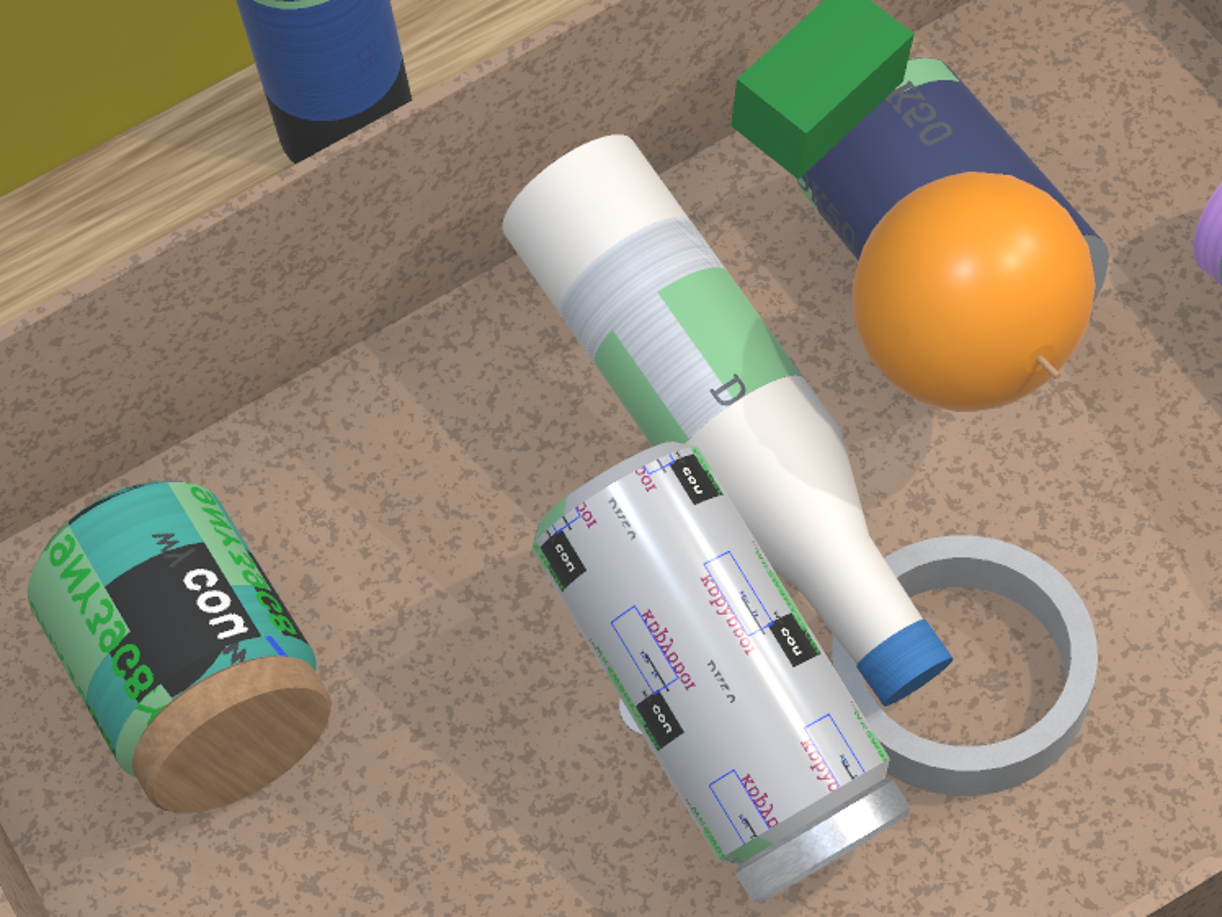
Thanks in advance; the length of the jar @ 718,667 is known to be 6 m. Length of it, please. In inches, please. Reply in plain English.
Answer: 6 m can't be right. It looks like about 6 in.
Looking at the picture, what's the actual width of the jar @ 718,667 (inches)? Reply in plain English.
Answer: I'd estimate 2.7 in.
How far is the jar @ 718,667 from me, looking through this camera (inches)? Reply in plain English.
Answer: 33.4 in from the camera.
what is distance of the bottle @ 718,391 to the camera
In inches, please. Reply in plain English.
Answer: Roughly 35.4 in from the viewpoint.
